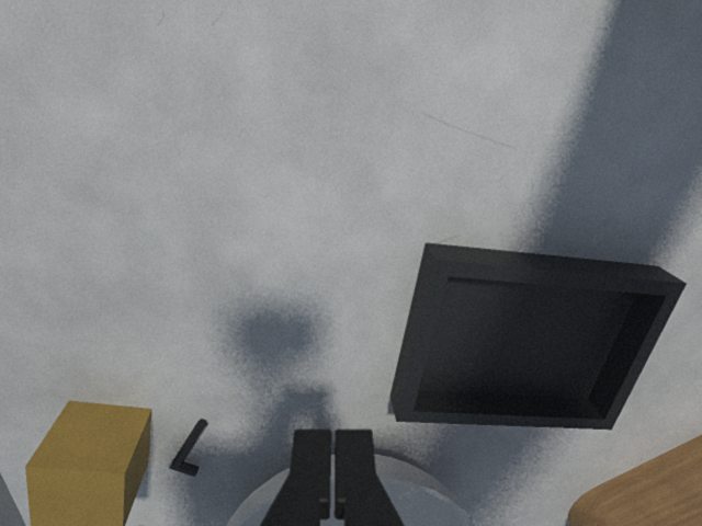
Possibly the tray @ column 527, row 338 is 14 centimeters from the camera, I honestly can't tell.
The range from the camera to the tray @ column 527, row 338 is 24.6 centimeters.
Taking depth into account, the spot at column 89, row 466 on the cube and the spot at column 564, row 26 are 28.2 centimeters apart.
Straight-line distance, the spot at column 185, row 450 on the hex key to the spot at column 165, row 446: 1.4 centimeters.
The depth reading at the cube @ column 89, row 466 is 20.7 centimeters.
